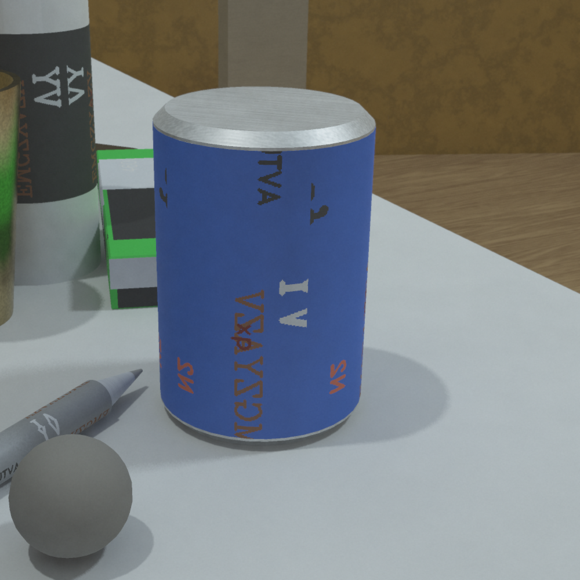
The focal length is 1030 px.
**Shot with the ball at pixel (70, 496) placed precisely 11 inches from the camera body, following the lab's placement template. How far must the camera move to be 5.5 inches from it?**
5.5 inches.

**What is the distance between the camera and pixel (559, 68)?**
Roughly 147.8 inches.

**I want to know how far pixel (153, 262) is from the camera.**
Roughly 17.9 inches.

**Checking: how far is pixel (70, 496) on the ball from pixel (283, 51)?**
Roughly 104.9 inches.

